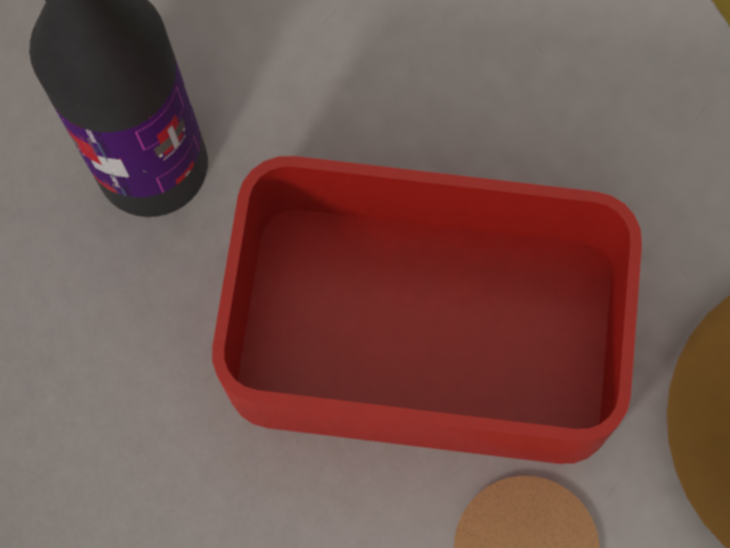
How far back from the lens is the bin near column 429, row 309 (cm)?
roughly 93.5 cm
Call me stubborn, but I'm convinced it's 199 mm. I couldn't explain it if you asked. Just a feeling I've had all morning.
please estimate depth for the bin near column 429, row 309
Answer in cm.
roughly 93.5 cm
